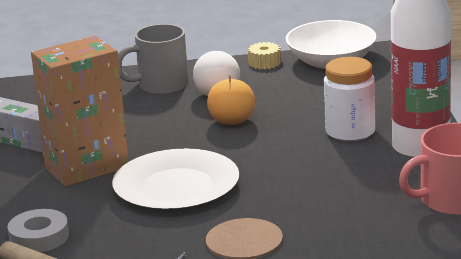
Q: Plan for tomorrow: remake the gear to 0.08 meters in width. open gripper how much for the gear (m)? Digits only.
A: 0.05
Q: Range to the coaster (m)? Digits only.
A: 1.66
